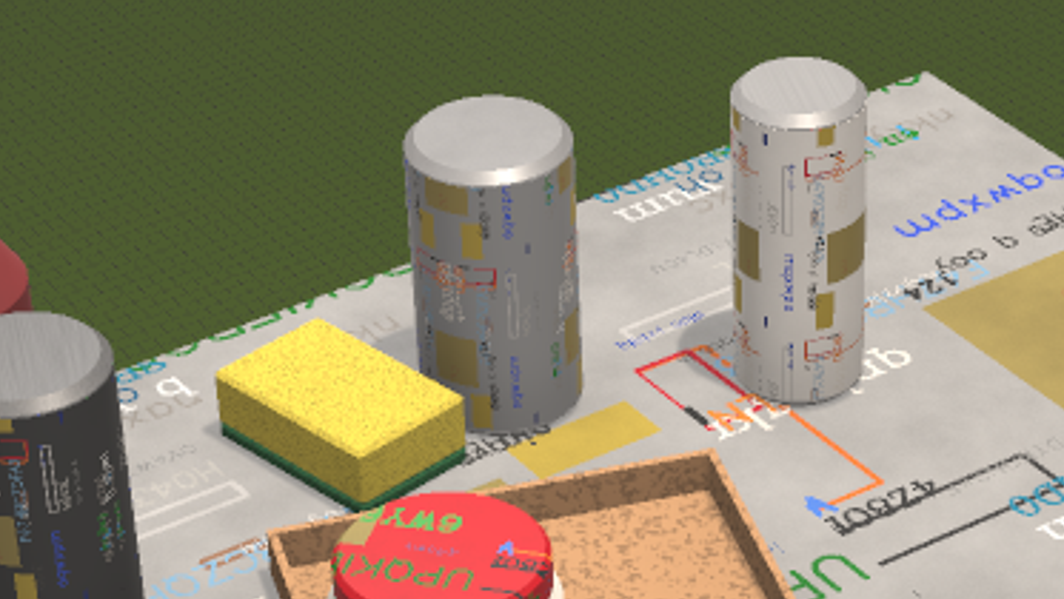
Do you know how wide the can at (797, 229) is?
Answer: 0.05 m.
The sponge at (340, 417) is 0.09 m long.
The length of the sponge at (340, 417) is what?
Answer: 0.09 m.
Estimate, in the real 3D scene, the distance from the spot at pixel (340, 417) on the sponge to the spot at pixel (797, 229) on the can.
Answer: 0.18 m.
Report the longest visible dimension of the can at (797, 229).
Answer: 0.13 m.
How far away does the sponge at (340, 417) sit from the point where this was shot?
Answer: 1.46 m.
